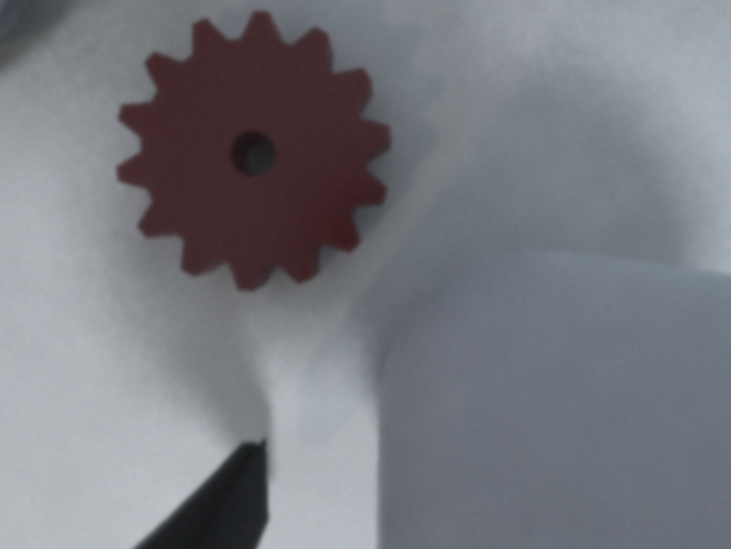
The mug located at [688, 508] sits 23 mm from the camera.
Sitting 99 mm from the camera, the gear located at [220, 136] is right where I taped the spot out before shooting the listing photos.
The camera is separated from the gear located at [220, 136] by 99 mm.
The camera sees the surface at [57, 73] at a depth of 110 mm.
